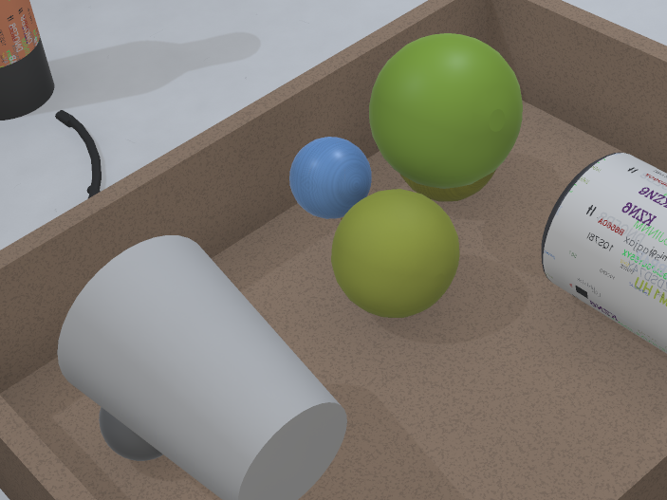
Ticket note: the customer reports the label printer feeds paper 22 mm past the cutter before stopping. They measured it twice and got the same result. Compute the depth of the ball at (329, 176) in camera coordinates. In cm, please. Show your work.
Actual span ≈ 4.2 cm
Opposite edges: (298, 203), (360, 150)
Span in the image = √((360 − 298)² + (203 − 150)²) = 82 px
Focal length ≈ 1240 px
Depth = focal length × actual span / span in the image = 1240 × 4.2 / 82 = 63.5 cm
